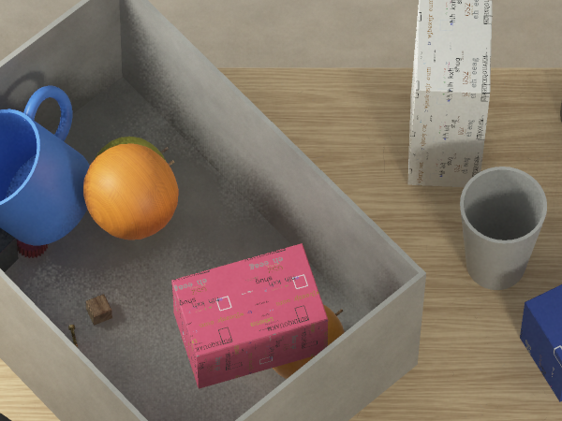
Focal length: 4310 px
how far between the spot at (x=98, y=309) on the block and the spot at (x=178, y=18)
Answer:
Approx. 78cm.
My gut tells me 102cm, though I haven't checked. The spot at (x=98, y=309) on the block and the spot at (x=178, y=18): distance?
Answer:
Approx. 78cm.
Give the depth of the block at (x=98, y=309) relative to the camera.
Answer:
Approx. 364cm.
